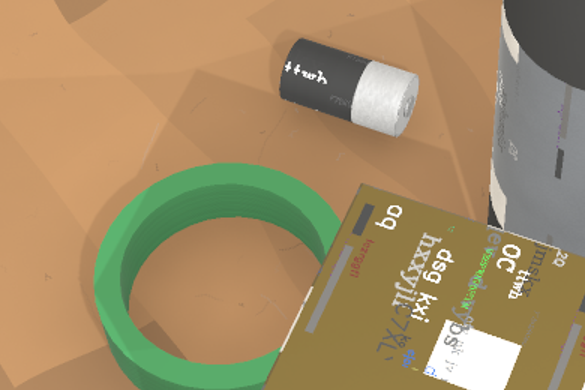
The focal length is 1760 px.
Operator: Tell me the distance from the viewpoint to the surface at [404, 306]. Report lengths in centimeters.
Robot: 44.3 cm
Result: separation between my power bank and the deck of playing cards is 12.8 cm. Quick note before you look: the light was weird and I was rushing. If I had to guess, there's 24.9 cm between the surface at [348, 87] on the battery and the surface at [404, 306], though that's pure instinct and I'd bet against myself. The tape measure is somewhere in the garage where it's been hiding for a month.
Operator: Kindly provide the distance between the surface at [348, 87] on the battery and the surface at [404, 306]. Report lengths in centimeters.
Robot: 25.5 cm
